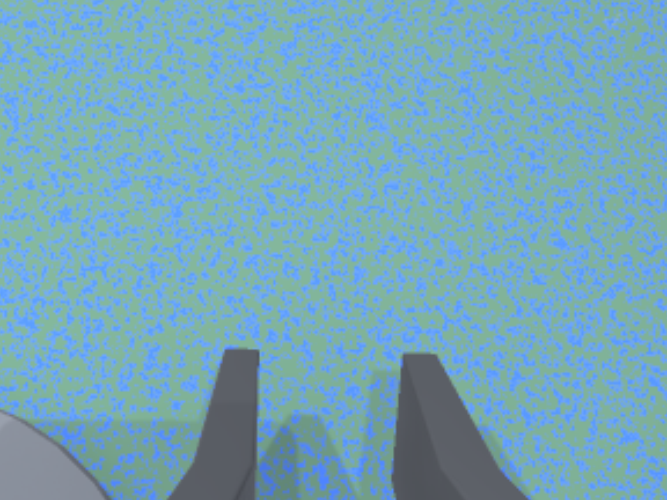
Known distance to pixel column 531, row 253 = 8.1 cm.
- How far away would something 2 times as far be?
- That comes to 16.2 cm.
